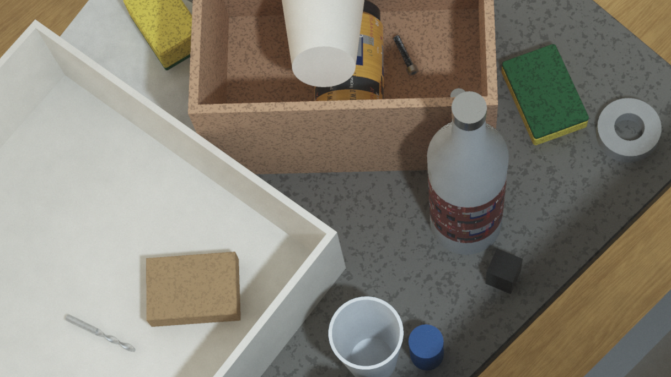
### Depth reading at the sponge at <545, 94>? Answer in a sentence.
The camera is 1.49 m from the sponge at <545, 94>.

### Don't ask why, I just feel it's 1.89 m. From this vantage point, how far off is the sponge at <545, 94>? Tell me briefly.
Around 1.49 m.

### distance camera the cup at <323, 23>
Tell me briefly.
1.38 m, roughly.

